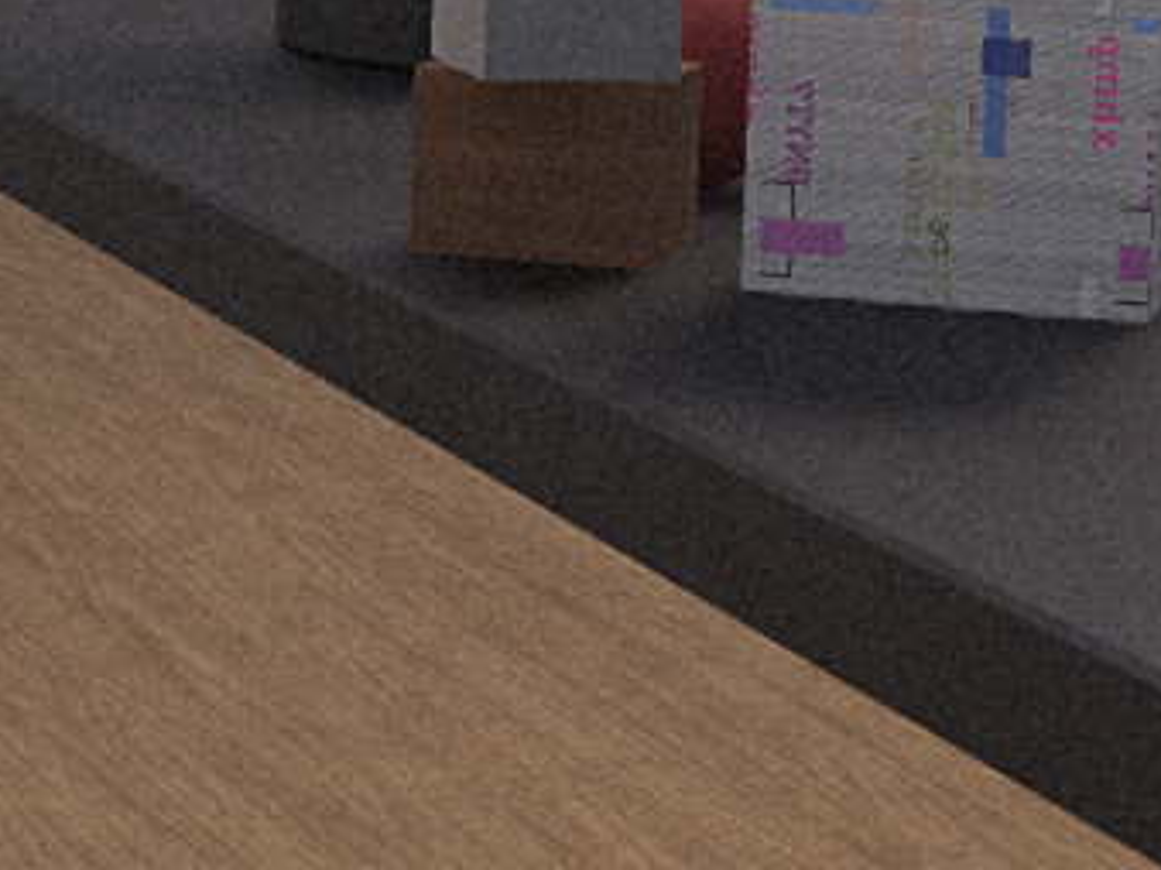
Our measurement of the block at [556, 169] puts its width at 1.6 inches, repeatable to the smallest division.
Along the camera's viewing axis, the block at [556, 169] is 40.2 inches out.
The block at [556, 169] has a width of 1.6 inches.
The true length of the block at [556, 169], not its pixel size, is 2.6 inches.
